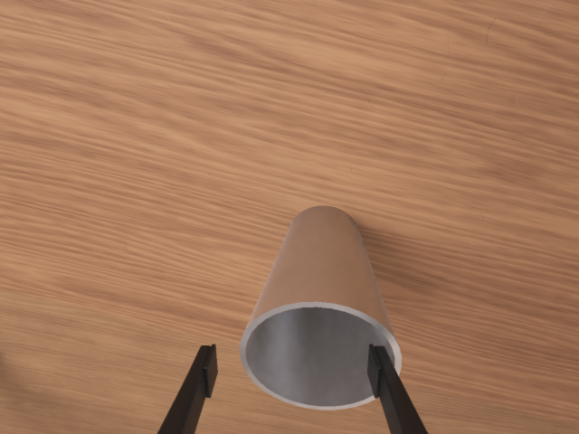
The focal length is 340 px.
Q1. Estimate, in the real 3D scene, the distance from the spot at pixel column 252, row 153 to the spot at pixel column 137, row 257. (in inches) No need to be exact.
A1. 5

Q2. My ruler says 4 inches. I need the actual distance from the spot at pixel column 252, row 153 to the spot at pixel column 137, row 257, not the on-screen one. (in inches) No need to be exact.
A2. 4

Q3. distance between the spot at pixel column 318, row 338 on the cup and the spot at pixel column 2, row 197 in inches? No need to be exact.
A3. 8

